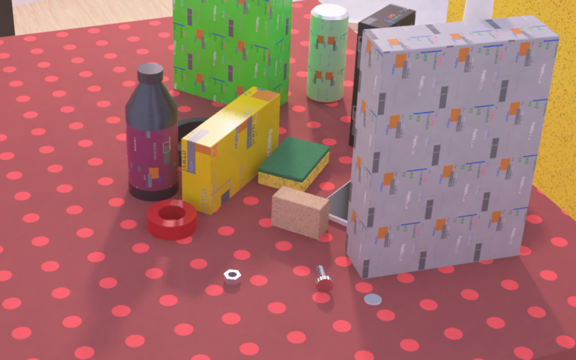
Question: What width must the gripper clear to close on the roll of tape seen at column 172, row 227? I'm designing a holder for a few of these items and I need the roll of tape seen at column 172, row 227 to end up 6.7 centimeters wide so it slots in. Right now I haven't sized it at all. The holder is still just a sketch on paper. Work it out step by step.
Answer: Depth ≈ 121.1 cm
Opposite edges: (146, 220), (196, 220)
Size in pixels = 196 − 146 = 50 px
Focal length ≈ 1060 px
True size = depth × size in pixels ÷ focal length = 121.1 × 50 ÷ 1060 = 5.7 cm
